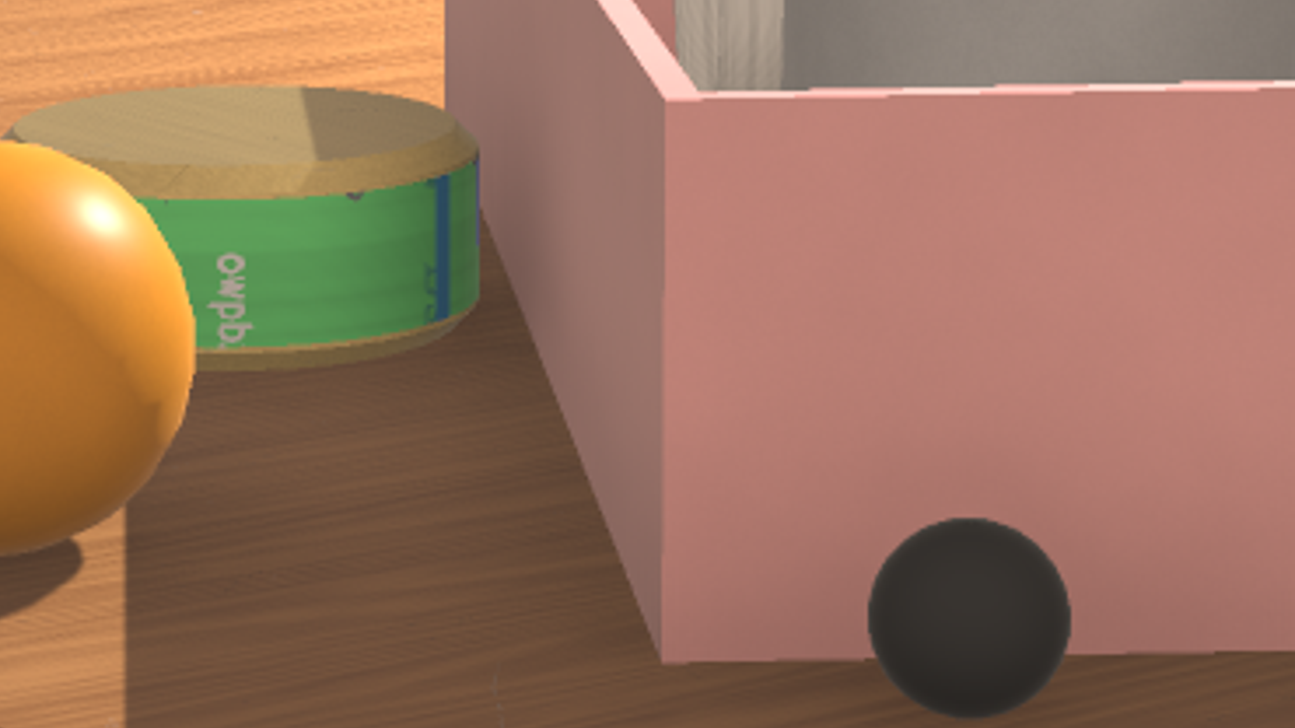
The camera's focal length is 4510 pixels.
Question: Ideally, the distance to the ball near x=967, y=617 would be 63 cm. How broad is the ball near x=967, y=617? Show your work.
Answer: Distance ≈ 55.8 cm
Endpoints: (897, 547), (1038, 688)
Size in the image = √((1038 − 897)² + (688 − 547)²) = 199 px
Real size = distance × size in the image ÷ focal length = 55.8 × 199 ÷ 4510 = 2.5 cm
